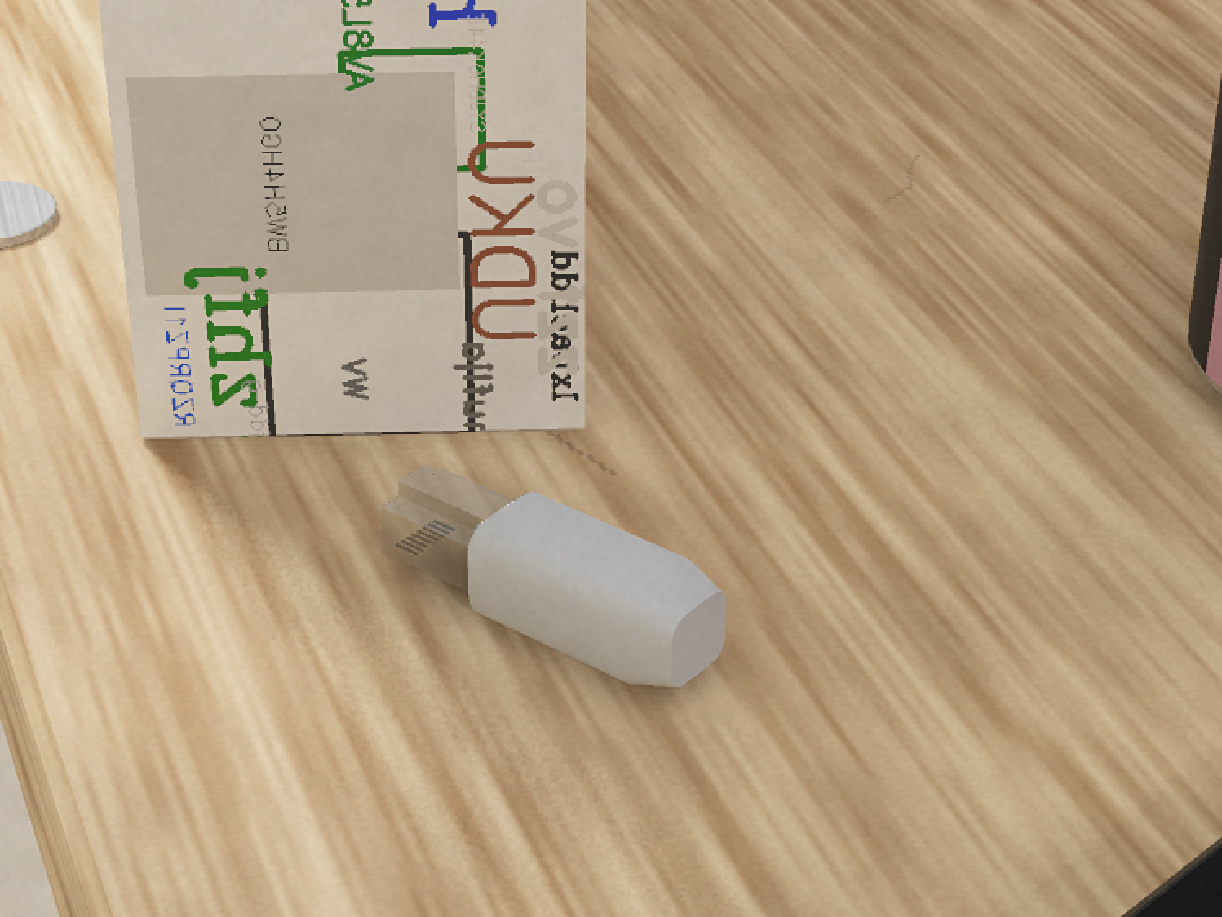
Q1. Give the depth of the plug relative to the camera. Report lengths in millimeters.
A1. About 335 mm.

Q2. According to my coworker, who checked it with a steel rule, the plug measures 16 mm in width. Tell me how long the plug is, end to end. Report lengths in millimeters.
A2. About 46 mm.

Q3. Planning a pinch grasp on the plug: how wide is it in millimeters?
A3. 16 mm.

